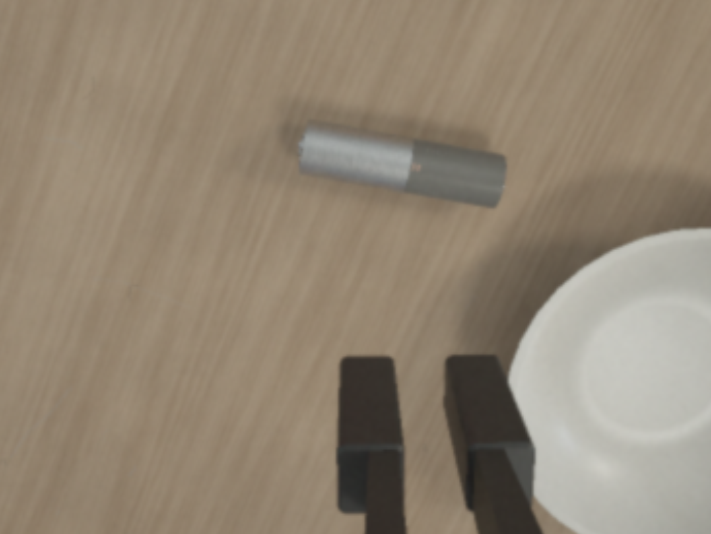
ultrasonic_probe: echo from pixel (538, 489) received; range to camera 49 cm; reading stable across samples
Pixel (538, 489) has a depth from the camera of 49 cm.
